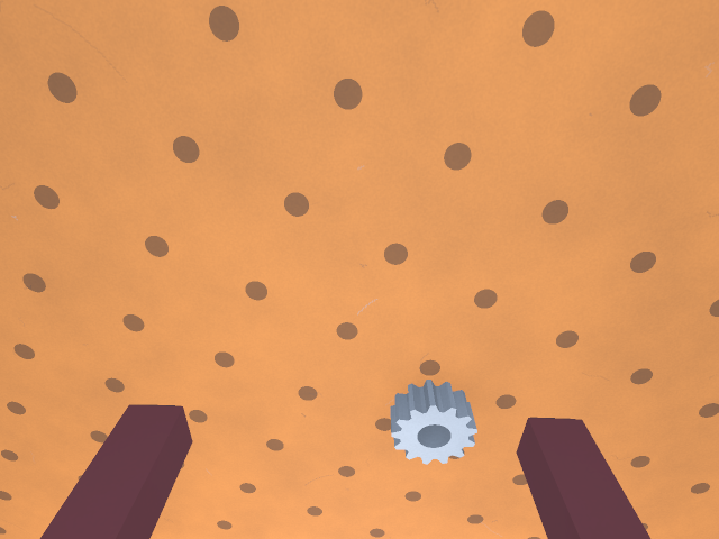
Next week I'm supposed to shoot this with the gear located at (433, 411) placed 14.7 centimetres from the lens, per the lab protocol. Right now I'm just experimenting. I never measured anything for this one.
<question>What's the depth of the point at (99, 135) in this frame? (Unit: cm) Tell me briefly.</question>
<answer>The distance between the lens and the point at (99, 135) is 11.9 cm.</answer>
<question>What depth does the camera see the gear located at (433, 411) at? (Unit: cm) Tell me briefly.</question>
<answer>The z-distance from the camera to the gear located at (433, 411) is 14.8 cm.</answer>
